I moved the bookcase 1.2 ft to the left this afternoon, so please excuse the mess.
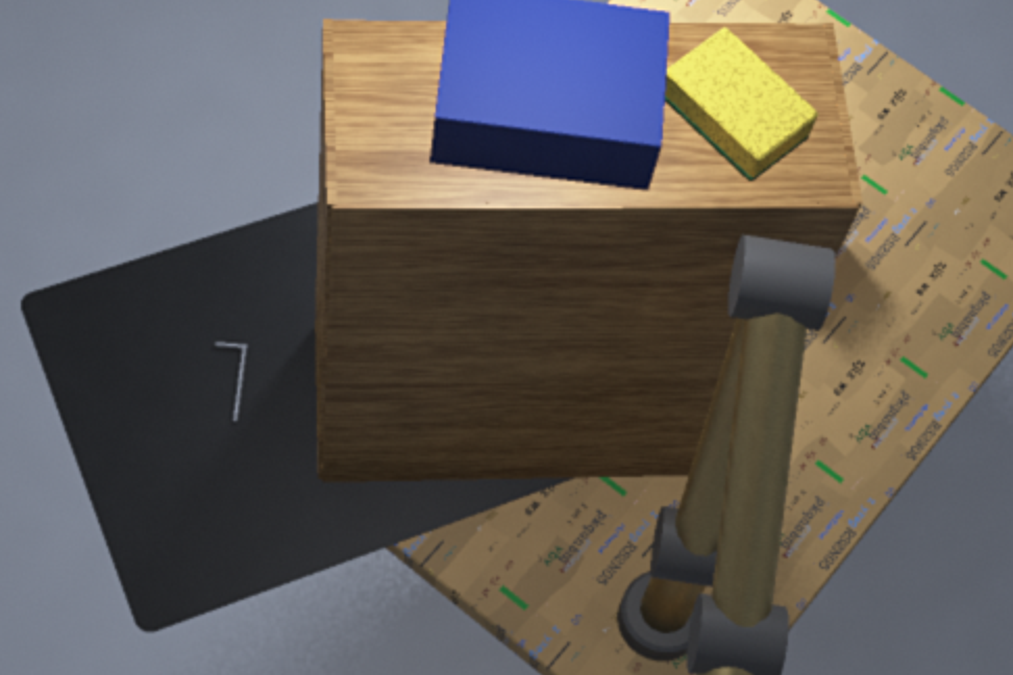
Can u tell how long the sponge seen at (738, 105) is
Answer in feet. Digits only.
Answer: 0.4
